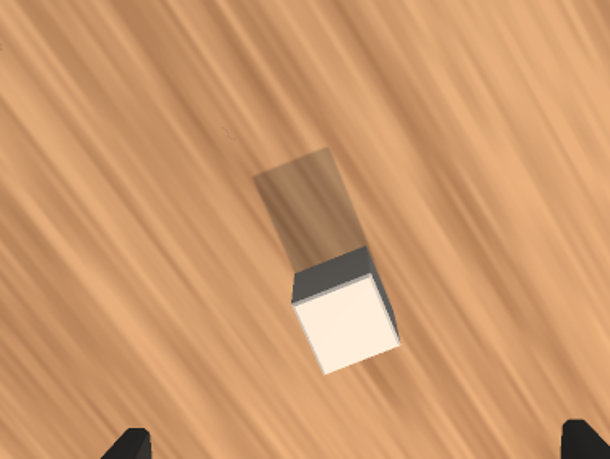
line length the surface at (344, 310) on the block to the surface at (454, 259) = 0.04 m
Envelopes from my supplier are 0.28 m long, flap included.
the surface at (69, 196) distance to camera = 0.2 m
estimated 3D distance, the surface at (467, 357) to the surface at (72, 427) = 0.12 m
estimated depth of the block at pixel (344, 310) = 0.19 m
